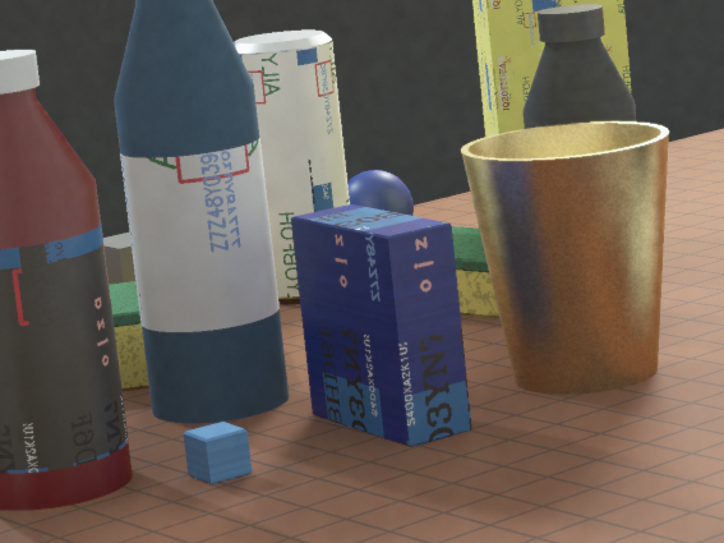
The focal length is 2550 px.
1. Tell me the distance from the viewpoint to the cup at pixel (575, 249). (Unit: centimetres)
It's roughly 104.7 centimeters from the lens.
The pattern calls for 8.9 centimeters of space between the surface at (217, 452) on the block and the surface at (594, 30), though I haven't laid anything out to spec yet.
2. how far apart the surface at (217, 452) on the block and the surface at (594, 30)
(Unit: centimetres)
About 28.8 centimeters.
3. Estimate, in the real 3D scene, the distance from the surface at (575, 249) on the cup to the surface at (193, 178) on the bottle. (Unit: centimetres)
Straight line: 16.2 centimeters.
